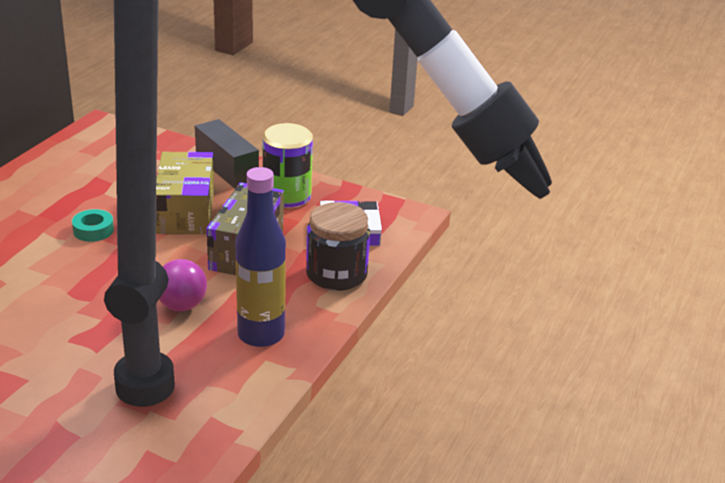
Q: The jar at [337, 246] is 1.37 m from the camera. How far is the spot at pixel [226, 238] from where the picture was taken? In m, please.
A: 1.4 m
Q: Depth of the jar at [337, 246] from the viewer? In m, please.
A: 1.37 m
